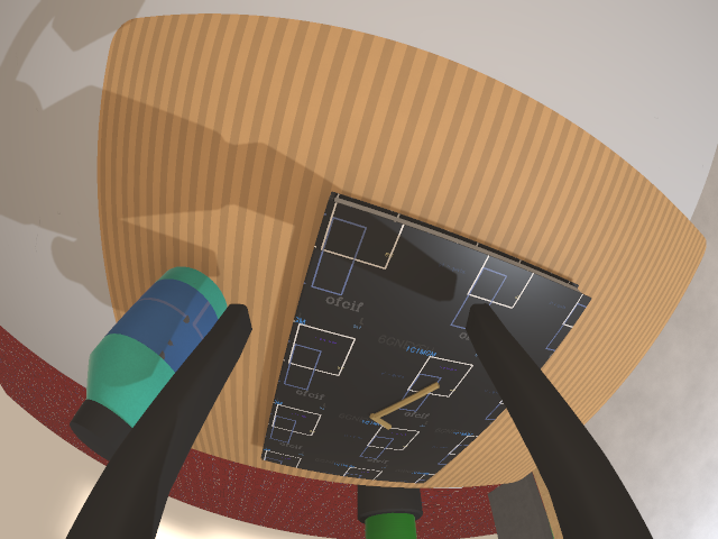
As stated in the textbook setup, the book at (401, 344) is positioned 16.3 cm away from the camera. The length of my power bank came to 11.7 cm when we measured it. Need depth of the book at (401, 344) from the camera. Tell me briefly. That's given as 16.3 cm.
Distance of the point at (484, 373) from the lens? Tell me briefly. The camera is 17.6 cm from the point at (484, 373).
